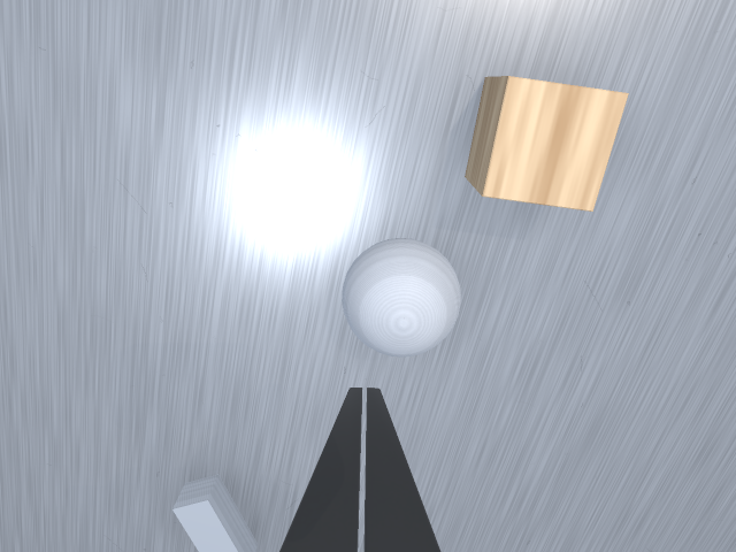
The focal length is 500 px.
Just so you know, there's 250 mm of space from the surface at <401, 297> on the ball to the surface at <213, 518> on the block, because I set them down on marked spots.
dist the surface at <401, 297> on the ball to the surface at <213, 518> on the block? 250 mm
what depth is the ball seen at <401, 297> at 269 mm
